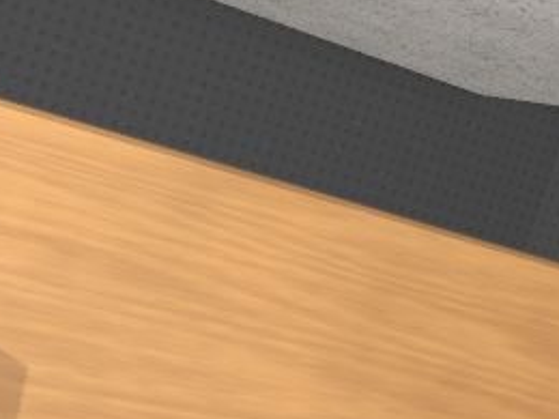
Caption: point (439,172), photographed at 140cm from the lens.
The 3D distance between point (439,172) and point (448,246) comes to 99.6cm.
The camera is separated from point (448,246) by 41.5cm.
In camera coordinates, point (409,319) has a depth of 41.3cm.
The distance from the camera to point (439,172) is 140cm.
